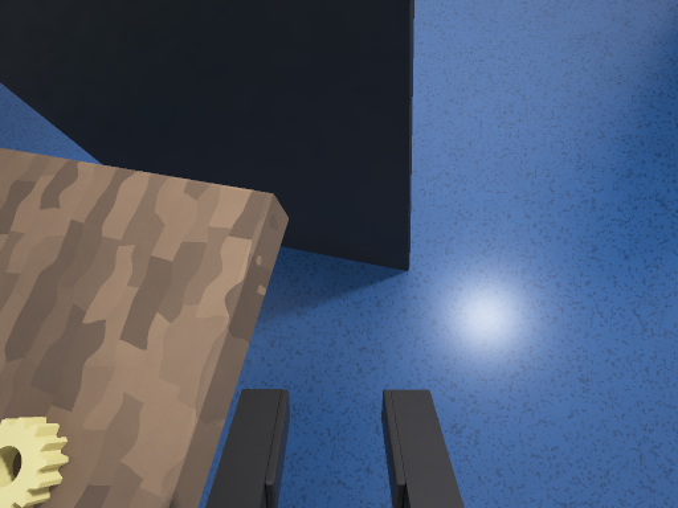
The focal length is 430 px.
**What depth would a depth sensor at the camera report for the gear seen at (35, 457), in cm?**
15cm

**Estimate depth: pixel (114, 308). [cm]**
17.6cm

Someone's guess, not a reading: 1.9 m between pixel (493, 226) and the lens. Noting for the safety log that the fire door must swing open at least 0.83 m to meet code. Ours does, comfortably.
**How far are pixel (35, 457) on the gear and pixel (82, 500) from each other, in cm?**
2.3cm

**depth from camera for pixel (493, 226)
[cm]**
109.3cm

